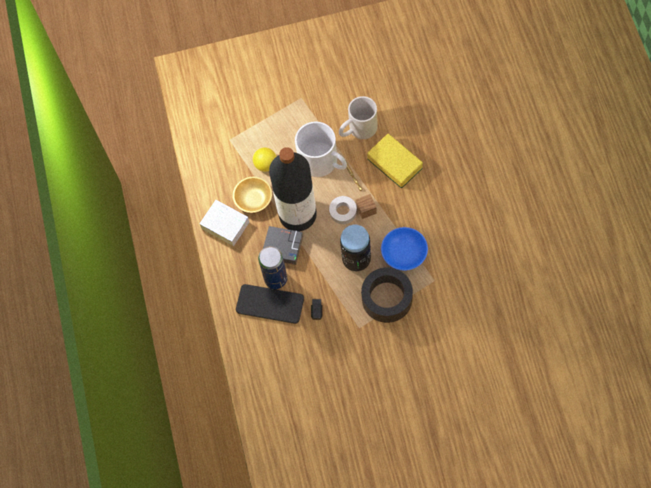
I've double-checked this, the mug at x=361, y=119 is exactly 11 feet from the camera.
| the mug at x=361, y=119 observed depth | 11 feet. |
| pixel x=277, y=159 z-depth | 9.7 feet. |
